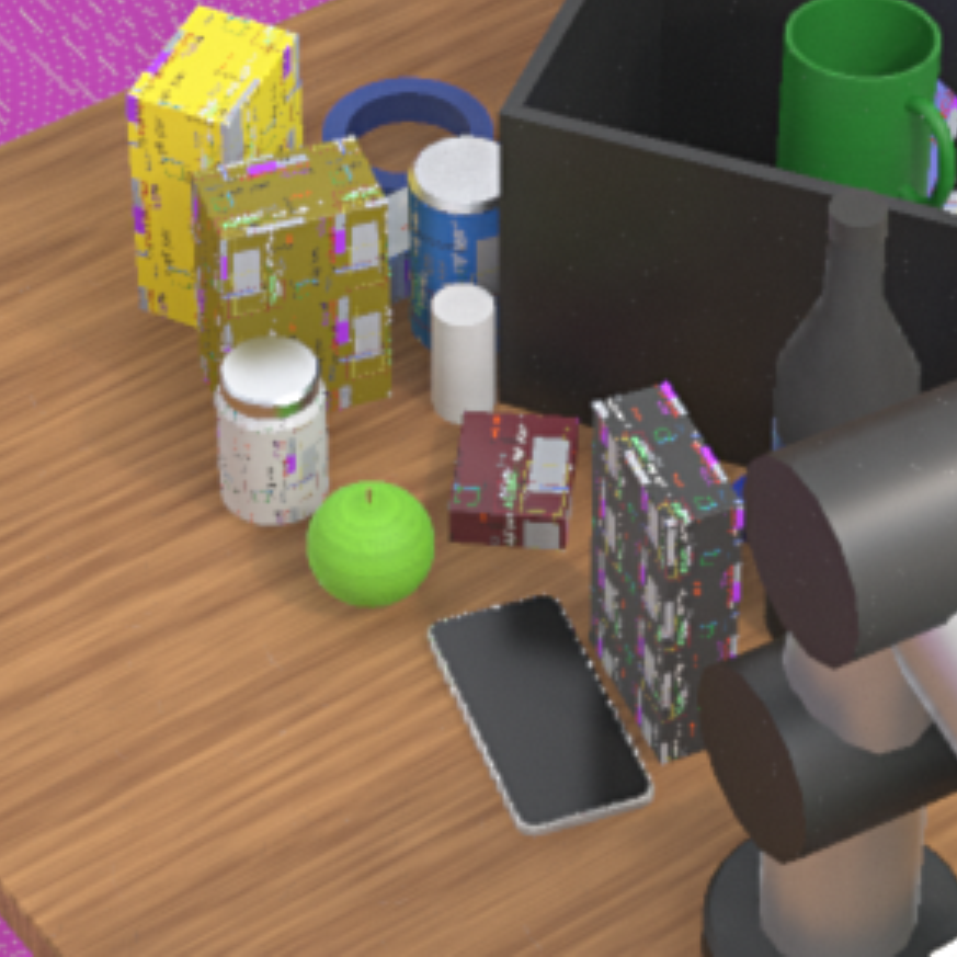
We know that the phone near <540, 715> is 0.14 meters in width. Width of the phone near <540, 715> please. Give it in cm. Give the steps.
Actual size ~ 14.0 cm (your figure)
There's nothing to calculate: the width is 14.0 cm.
